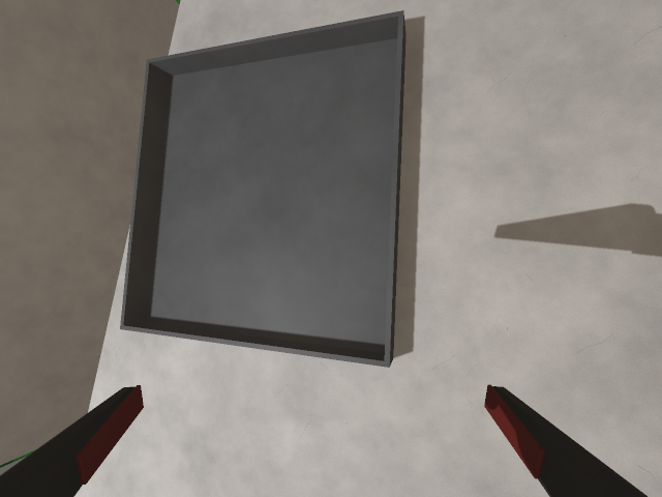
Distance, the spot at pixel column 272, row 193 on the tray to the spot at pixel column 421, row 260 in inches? 6.4 in
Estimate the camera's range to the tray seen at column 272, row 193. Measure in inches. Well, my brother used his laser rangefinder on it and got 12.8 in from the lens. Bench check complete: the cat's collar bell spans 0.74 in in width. 12.8 in
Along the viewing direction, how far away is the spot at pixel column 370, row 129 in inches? 11.8 in
